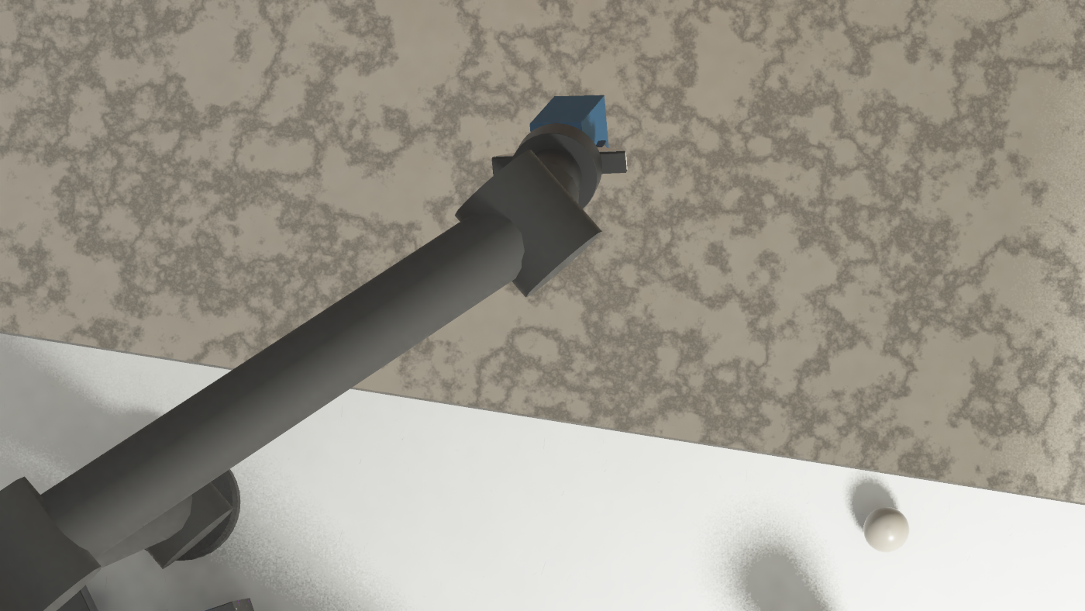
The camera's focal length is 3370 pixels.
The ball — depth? 2.91 metres
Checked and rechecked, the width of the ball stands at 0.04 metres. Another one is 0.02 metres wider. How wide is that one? 0.06 metres
